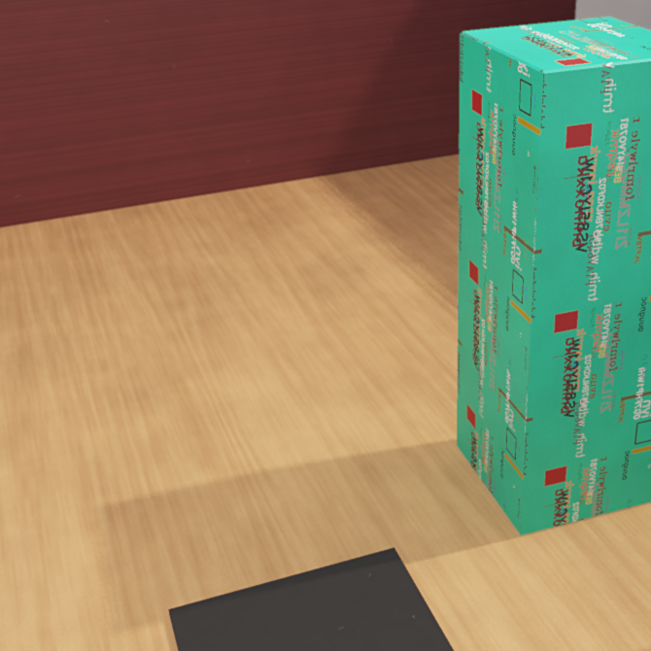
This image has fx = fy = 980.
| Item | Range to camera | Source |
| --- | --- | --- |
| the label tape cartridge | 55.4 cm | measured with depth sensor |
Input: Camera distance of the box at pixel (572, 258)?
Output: around 36.7 cm
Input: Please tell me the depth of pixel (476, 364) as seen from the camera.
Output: around 44 cm
